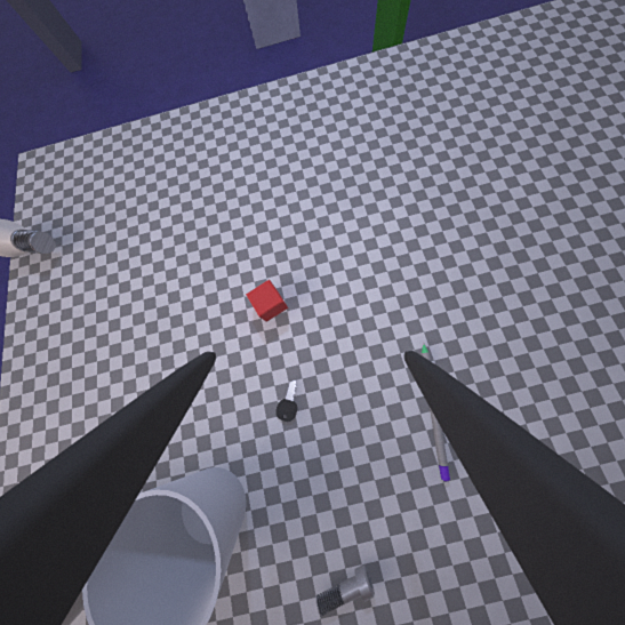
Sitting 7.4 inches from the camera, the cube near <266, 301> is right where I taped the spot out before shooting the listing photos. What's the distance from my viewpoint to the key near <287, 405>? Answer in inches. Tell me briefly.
The range from the camera to the key near <287, 405> is 7.4 inches.
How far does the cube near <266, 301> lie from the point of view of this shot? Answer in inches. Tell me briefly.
Seen from the camera, the cube near <266, 301> lies at a depth of 7.4 inches.
